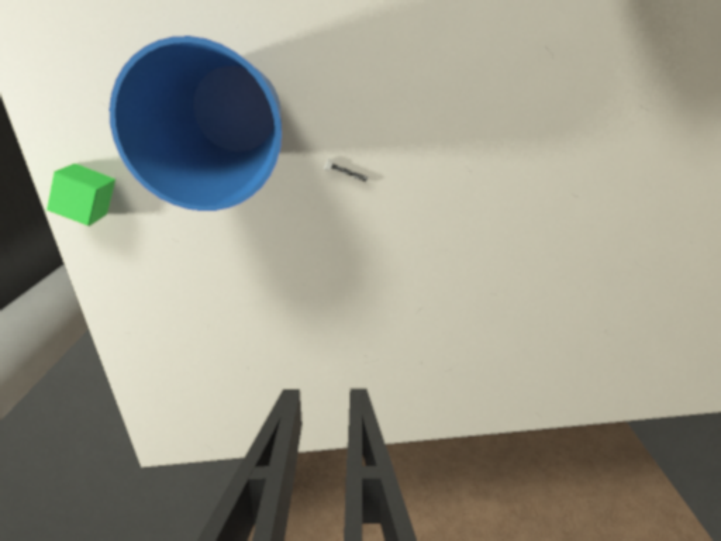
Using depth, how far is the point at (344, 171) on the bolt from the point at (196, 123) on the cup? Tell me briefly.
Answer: It's about 10.5 cm.
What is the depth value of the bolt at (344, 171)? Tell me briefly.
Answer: I'd say 35.7 cm.
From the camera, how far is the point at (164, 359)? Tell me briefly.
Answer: Estimated at 42.6 cm.
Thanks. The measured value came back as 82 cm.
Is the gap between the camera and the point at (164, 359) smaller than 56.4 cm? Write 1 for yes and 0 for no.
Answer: 0
